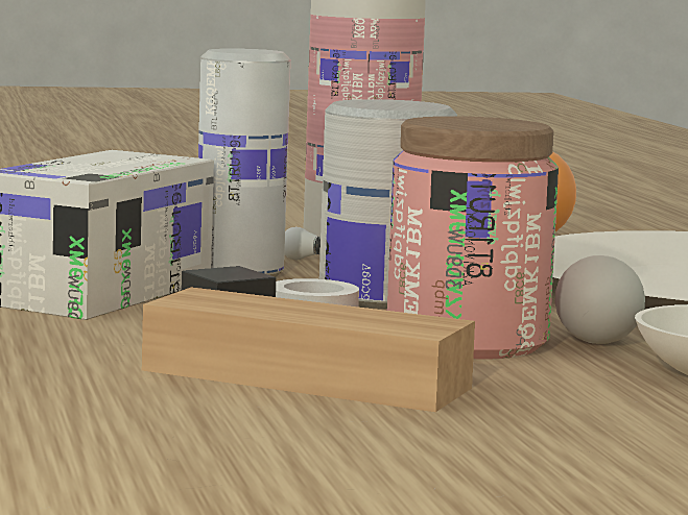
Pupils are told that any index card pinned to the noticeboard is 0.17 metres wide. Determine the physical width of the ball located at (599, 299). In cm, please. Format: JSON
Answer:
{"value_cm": 4.4}
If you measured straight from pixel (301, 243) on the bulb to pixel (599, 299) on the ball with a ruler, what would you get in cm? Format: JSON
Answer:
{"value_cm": 27.2}
